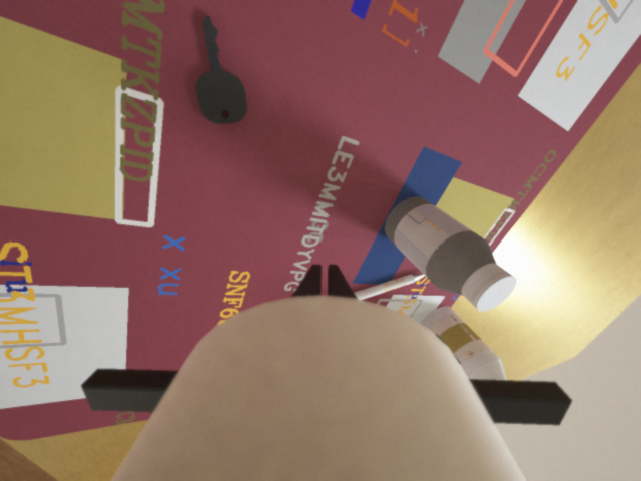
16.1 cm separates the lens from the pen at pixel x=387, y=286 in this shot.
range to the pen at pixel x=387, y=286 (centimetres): 16.1
